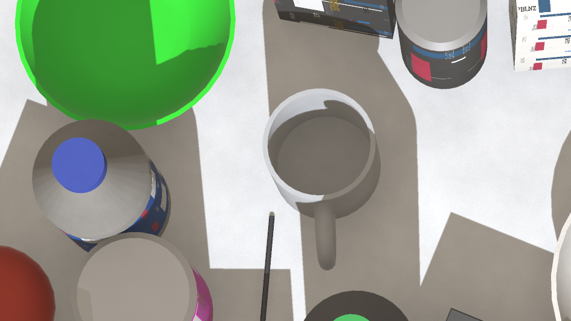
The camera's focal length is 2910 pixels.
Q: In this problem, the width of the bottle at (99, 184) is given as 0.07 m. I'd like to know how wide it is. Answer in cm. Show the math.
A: Actual size: about 7.0 cm, as given
No estimate is needed, so the answer is 7.0 cm.
